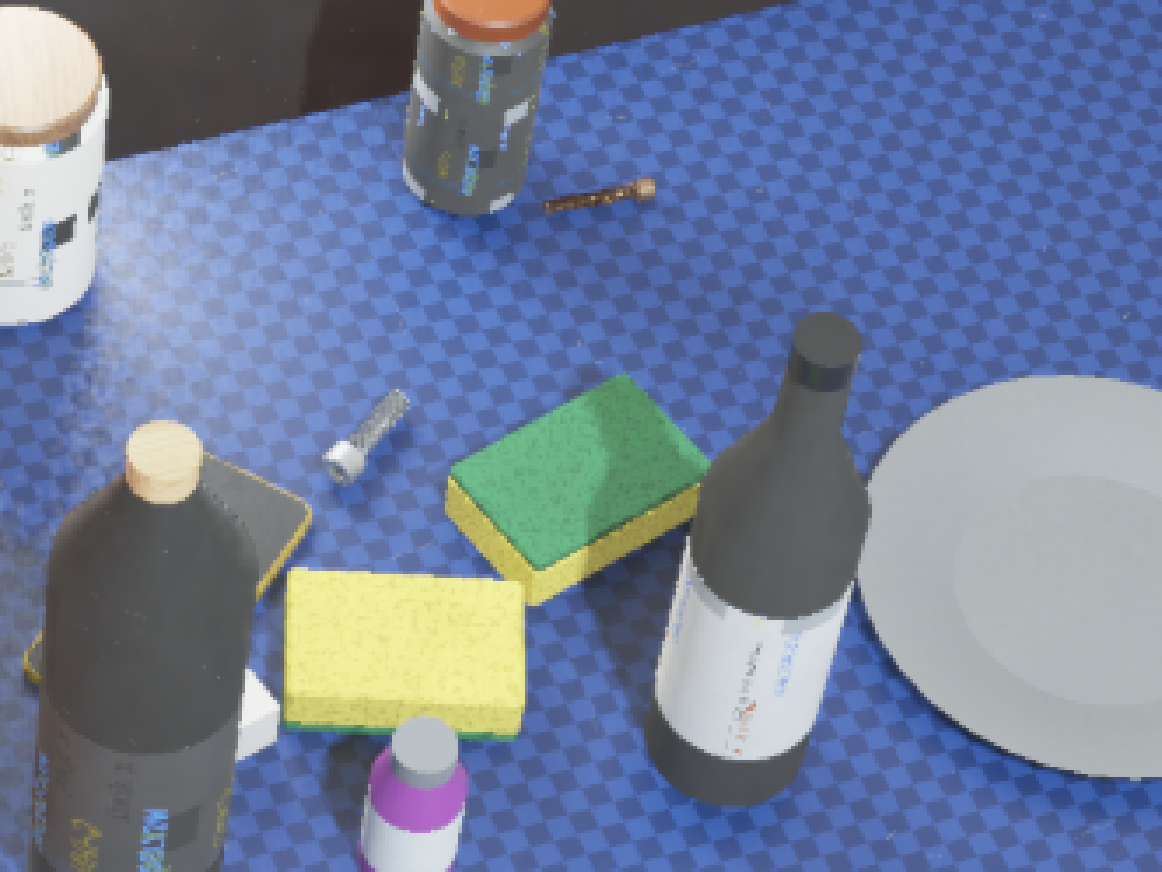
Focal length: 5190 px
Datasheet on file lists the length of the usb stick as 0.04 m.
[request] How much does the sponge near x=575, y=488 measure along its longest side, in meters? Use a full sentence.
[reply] The span of the sponge near x=575, y=488 along its longest direction is 0.11 m.
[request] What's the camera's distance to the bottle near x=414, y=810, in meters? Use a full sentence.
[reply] The camera is separated from the bottle near x=414, y=810 by 2.3 m.
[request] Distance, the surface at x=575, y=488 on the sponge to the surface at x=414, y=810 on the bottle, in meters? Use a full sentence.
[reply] Measured point to point, the surface at x=575, y=488 on the sponge and the surface at x=414, y=810 on the bottle are 0.23 m apart.
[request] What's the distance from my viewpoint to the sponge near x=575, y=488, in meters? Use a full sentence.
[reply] The camera sees the sponge near x=575, y=488 at a depth of 2.47 m.
